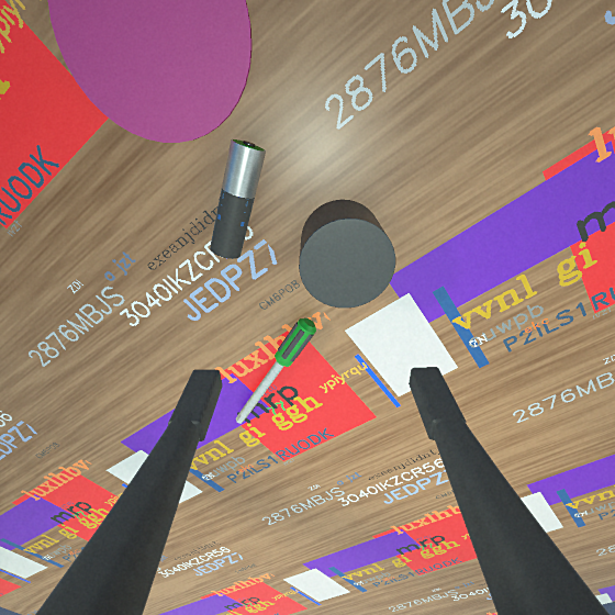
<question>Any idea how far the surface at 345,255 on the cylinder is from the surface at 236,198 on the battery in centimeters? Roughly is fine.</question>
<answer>7</answer>
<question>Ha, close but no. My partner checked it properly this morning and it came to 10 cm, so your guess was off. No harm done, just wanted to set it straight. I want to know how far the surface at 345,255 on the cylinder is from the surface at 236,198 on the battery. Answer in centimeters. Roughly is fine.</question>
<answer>10</answer>
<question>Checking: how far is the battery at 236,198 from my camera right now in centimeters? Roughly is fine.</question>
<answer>27</answer>
